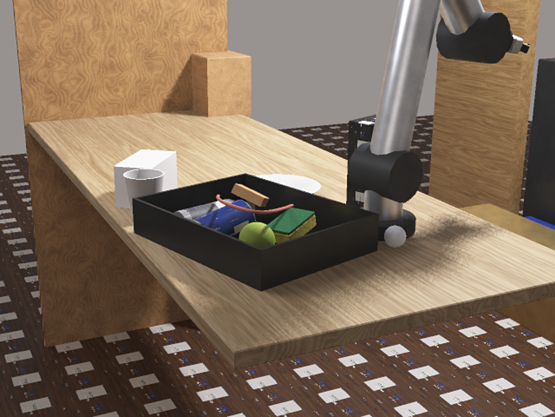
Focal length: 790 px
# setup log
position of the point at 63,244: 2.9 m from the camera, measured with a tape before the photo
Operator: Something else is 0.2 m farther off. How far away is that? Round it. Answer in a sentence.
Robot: Going by the figure you gave, it's 3.1 m.
